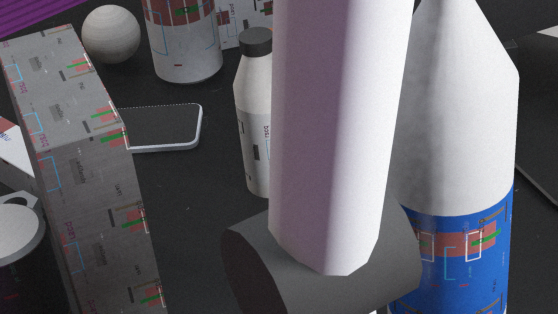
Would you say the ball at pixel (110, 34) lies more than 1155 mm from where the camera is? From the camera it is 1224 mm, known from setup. Yes.
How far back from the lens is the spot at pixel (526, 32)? 915 mm.
